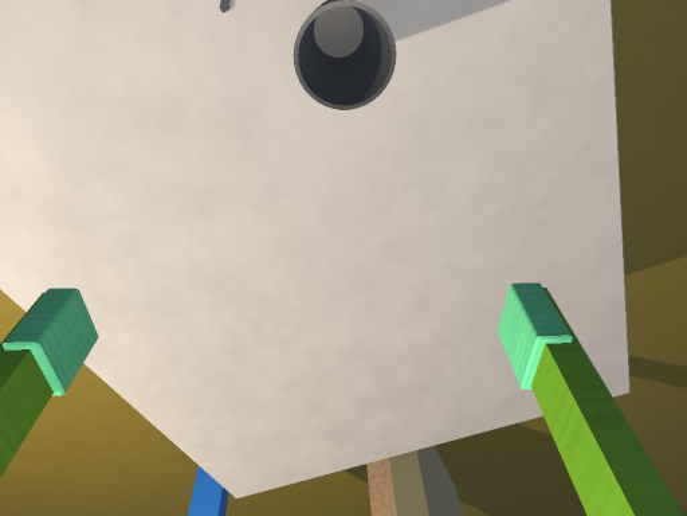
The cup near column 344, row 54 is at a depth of 384 millimetres.
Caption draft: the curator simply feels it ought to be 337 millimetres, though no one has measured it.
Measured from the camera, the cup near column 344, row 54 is 384 millimetres away.
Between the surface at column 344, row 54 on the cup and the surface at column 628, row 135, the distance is 1132 millimetres.
